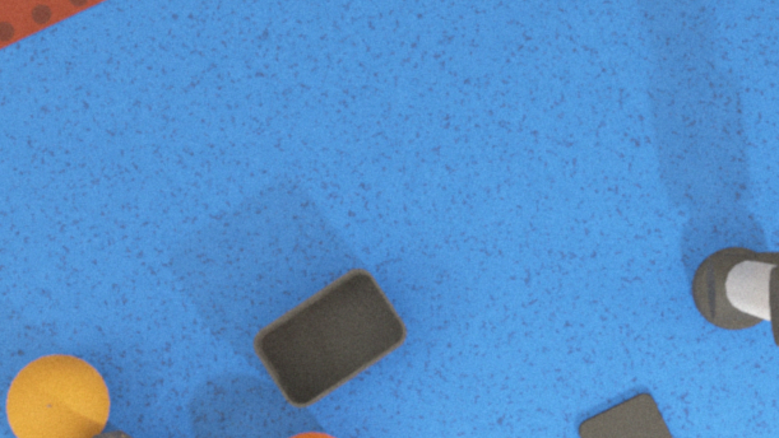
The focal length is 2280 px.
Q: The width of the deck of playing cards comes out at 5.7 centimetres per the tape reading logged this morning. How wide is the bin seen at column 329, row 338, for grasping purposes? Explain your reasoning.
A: Distance from the camera ≈ 189.6 cm
Edges: (305, 301), (355, 376)
Size in pixels = √((355 − 305)² + (376 − 301)²) = 90 px
True size = distance from the camera × size in pixels ÷ focal length = 189.6 × 90 ÷ 2280 = 7.5 cm
